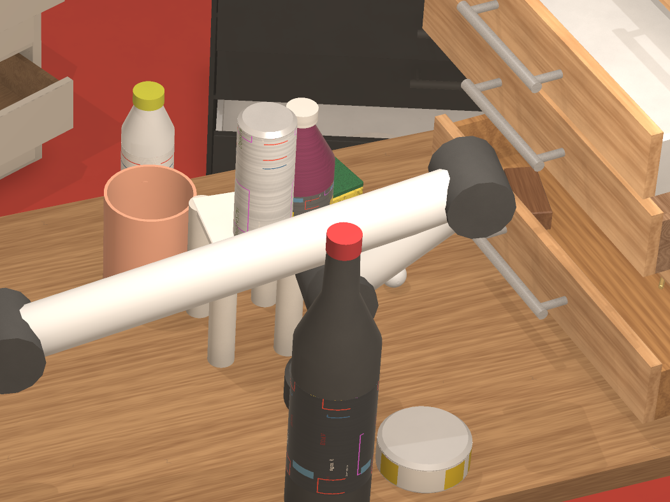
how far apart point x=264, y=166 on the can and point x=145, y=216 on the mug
approximately 0.8ft
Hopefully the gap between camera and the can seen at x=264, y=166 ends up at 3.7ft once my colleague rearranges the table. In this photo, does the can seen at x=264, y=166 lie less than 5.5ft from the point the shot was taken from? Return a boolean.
false
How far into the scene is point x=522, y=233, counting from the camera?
approximately 10.3ft
